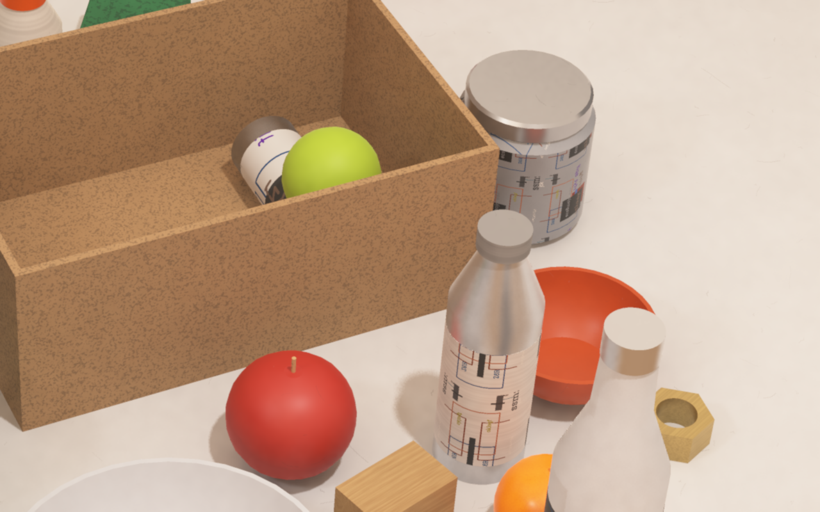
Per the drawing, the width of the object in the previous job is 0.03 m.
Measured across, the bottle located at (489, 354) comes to 0.05 m.
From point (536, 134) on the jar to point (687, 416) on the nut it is 0.2 m.
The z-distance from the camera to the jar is 1.54 m.
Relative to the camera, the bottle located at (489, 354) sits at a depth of 1.37 m.
